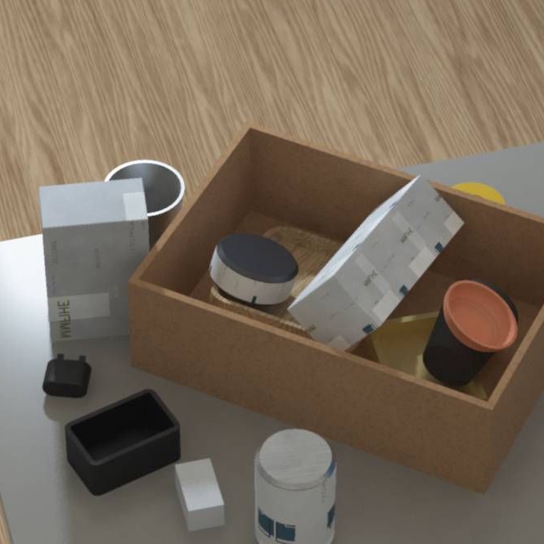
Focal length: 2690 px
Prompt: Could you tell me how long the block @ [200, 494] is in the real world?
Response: 6 centimetres.

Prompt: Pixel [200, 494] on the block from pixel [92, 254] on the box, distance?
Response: 27 centimetres.

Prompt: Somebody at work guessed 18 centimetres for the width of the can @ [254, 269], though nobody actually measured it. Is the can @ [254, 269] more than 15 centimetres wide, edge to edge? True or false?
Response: False.

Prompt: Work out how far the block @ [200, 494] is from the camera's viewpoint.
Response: 252 centimetres.

